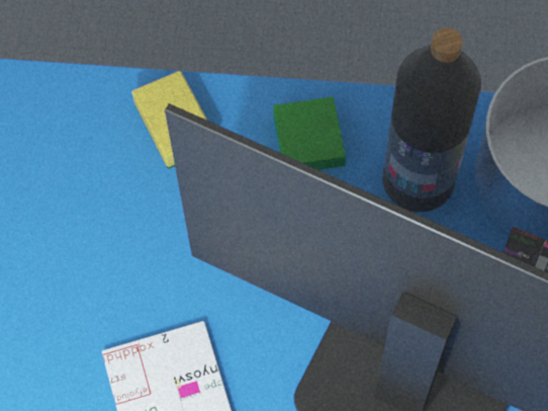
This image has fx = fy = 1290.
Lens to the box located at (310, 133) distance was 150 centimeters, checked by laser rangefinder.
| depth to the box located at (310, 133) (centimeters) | 150 |
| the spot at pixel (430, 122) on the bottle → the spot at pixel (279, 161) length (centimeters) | 29.2 |
